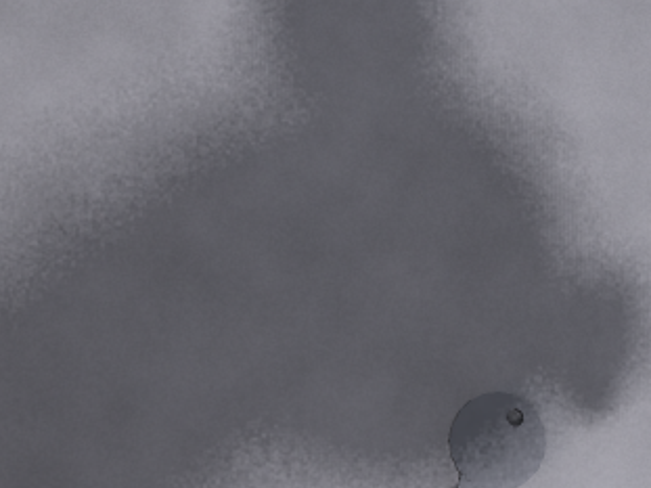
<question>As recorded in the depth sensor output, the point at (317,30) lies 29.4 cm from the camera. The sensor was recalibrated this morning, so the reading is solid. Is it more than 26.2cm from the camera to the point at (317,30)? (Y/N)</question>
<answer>Y</answer>
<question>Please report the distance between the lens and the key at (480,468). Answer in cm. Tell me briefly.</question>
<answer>26.3cm from the camera.</answer>
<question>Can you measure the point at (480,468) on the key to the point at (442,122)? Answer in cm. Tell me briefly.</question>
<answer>10cm</answer>
